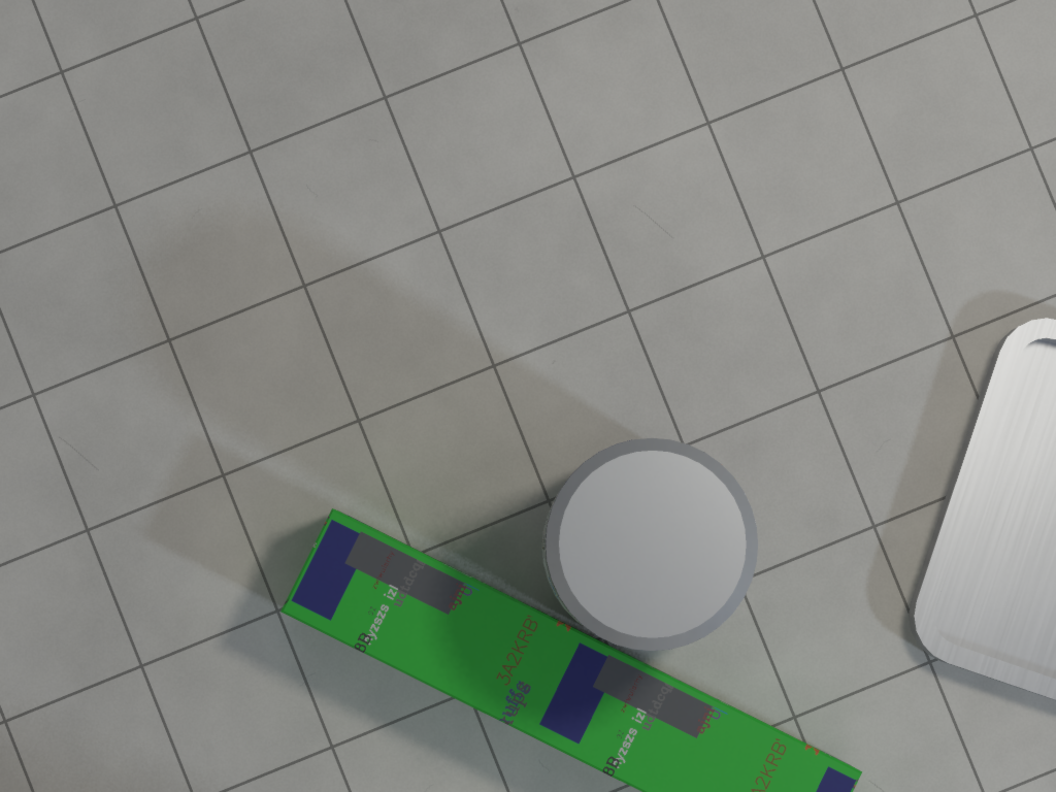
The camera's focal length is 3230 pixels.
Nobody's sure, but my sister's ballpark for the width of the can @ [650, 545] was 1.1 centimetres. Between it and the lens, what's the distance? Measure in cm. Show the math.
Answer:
Physical size: about 6.6 cm
Edges: (565, 482), (738, 606)
Size in the image = sqrt((738 - 565)^2 + (606 - 482)^2) = 213 px
Distance from the camera = focal length * physical size / size in the image = 3230 * 6.6 / 213 = 100.1 cm
